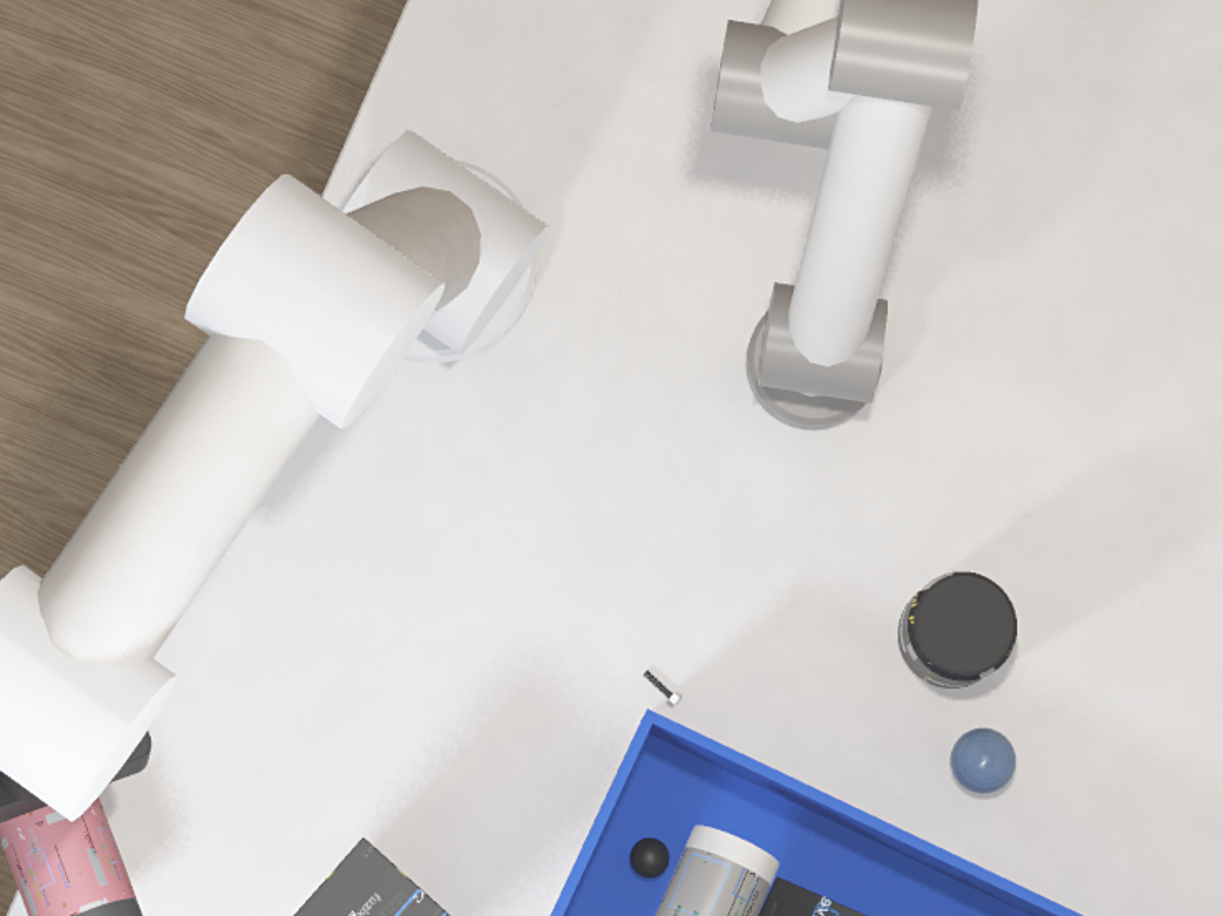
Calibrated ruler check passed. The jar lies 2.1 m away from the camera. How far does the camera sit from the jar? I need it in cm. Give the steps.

Distance from the camera ≈ 210.0 cm (from the question)
There's nothing to calculate: the depth is 210.0 cm.
